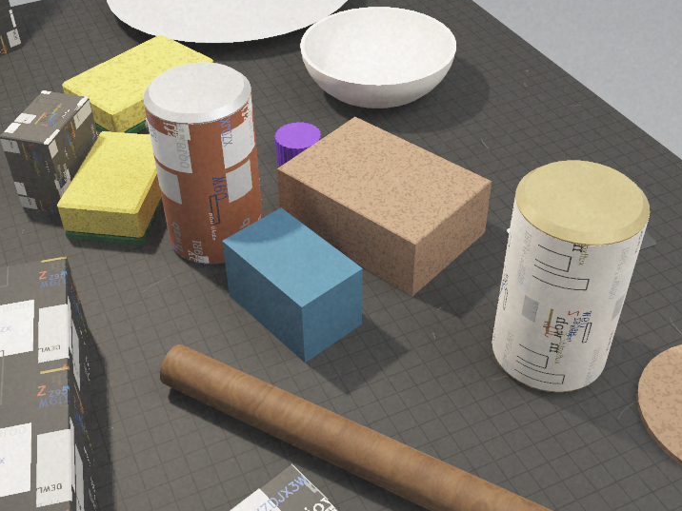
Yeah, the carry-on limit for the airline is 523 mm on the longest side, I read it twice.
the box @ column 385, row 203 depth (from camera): 560 mm
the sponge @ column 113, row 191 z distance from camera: 596 mm
